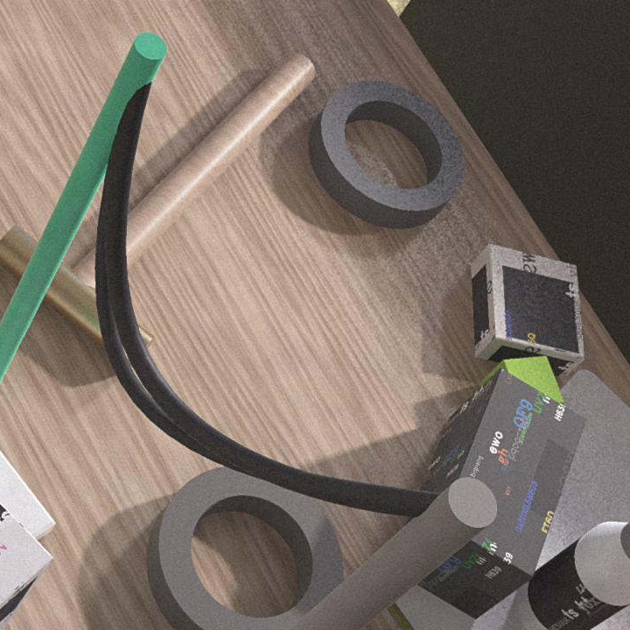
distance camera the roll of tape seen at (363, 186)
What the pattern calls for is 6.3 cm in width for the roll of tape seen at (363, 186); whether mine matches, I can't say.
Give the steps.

Actual size ≈ 10.9 cm
Edge pixels: (323, 108), (448, 202)
Apparent size = √((448 - 323)² + (202 - 108)²) = 156 px
Focal length ≈ 1630 px
Depth = focal length · actual size / apparent size = 1630 · 10.9 / 156 = 113.9 cm
